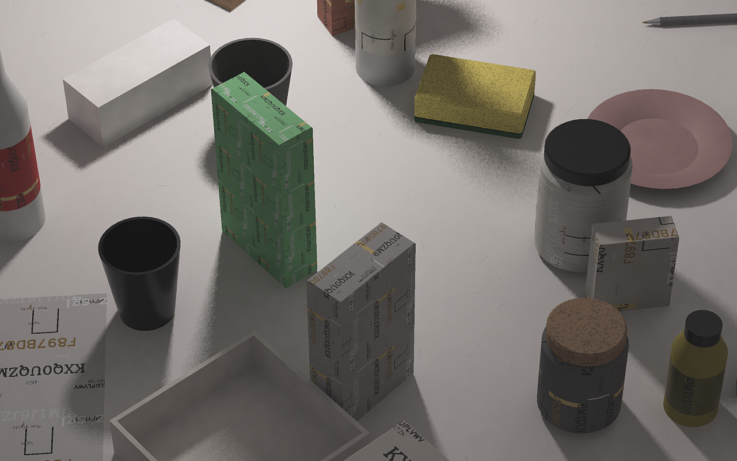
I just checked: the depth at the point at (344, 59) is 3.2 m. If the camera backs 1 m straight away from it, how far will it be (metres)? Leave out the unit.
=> 4.2
